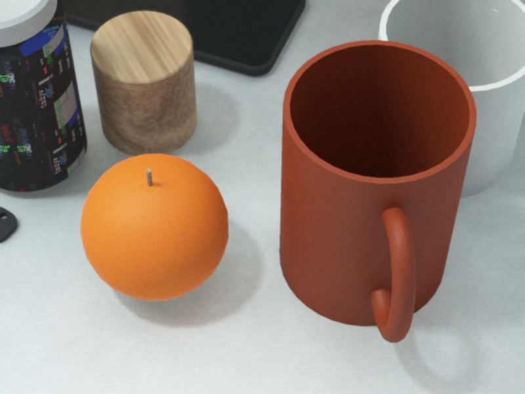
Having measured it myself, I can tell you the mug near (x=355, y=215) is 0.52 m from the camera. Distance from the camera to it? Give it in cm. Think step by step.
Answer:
Distance = 52.0 cm (as stated)
Answer: 52.0 cm
